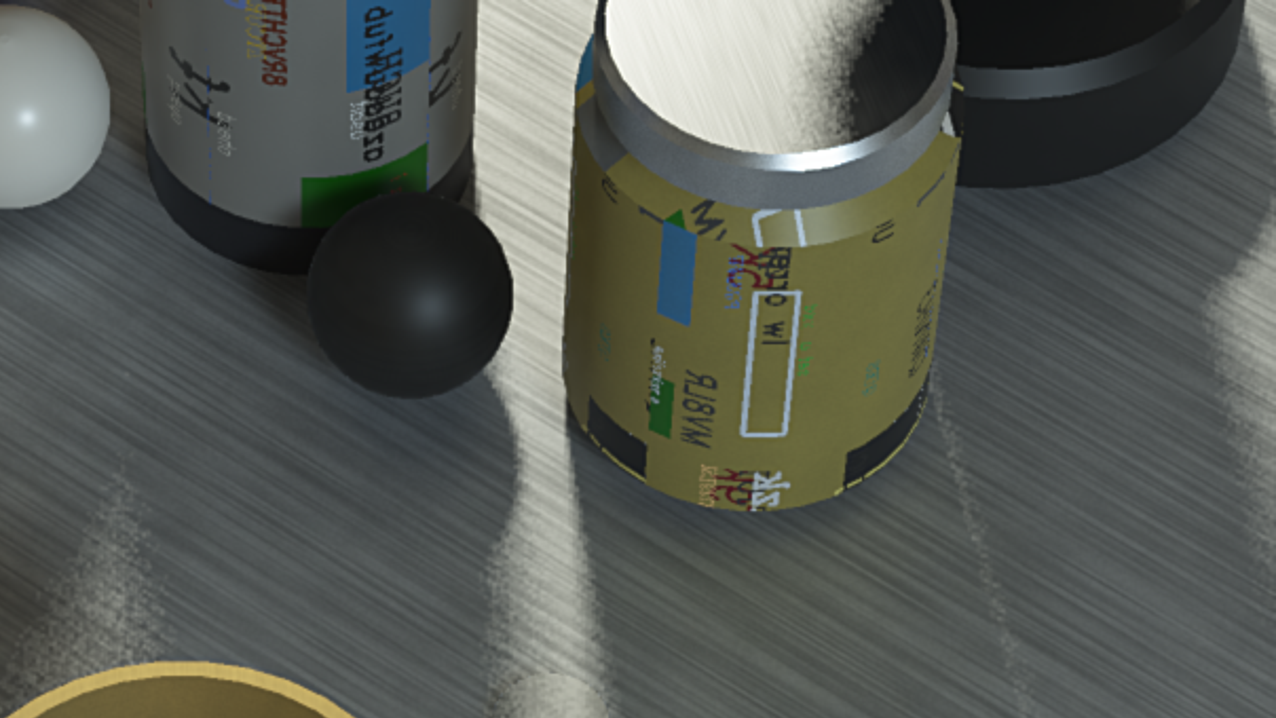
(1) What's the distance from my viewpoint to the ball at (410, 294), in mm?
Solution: 1132
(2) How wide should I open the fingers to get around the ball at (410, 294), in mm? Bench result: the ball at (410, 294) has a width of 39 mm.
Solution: 39
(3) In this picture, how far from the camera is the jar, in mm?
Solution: 1078
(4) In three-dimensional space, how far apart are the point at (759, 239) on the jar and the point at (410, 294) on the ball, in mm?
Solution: 84
